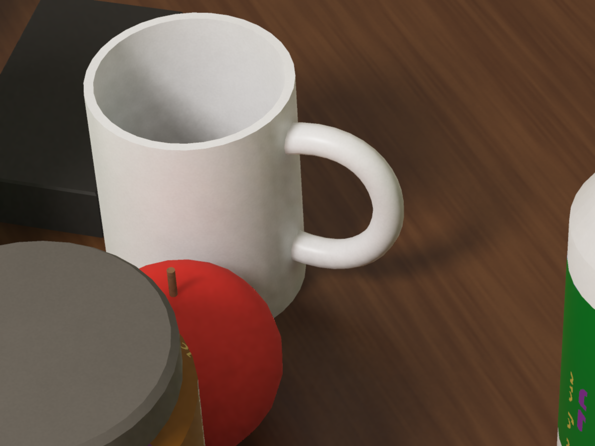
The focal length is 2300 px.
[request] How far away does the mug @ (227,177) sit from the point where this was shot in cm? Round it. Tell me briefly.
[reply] 70 cm, roughly.
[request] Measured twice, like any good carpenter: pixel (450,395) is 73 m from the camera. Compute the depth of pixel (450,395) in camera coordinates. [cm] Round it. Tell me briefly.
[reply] I think there's been a mix-up: it looks like 73 cm, not 73 m.
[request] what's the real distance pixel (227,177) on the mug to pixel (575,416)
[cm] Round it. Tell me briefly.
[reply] 13 cm
